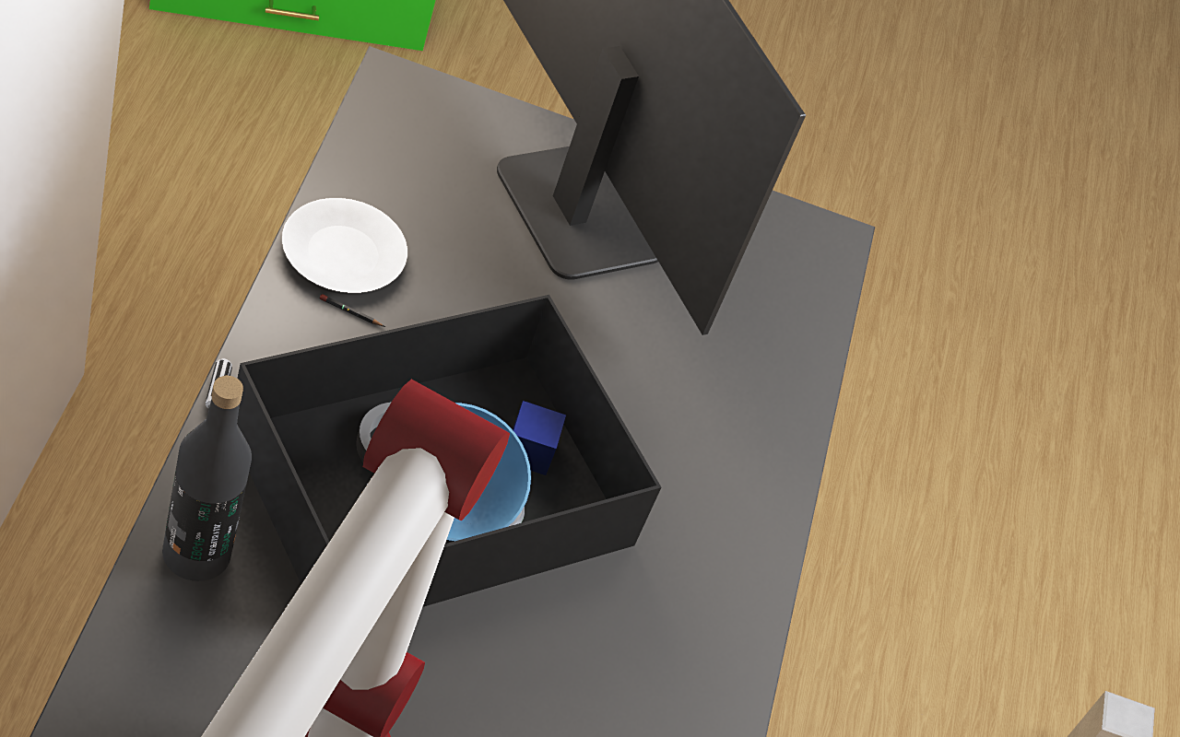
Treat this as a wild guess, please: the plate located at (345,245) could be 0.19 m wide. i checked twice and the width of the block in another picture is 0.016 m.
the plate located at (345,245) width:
0.16 m
